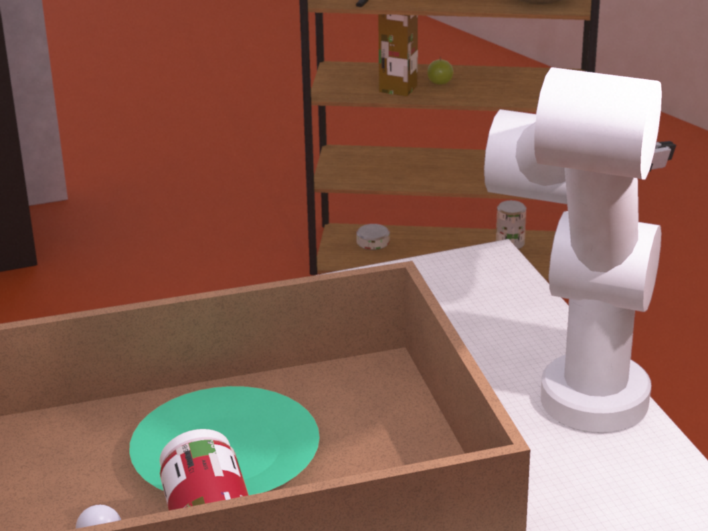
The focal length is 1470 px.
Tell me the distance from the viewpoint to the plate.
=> 170 cm
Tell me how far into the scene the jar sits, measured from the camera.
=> 149 cm
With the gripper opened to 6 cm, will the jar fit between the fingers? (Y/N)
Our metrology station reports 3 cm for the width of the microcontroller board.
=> N
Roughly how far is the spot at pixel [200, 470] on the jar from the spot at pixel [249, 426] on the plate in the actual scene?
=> 21 cm
